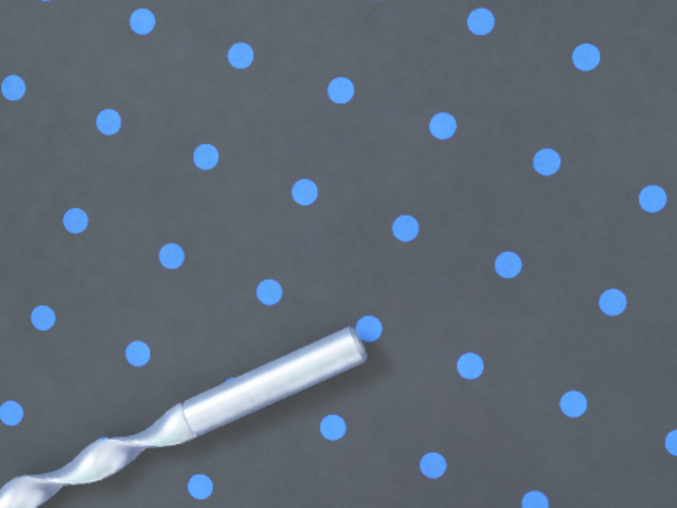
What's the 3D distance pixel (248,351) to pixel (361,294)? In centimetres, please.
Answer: The direct distance between pixel (248,351) and pixel (361,294) works out to 2.1cm.
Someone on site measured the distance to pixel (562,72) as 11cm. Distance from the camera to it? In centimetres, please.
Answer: The z-distance from the camera to pixel (562,72) is 11cm.
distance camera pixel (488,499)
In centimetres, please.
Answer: In camera coordinates, pixel (488,499) has a depth of 11.2cm.
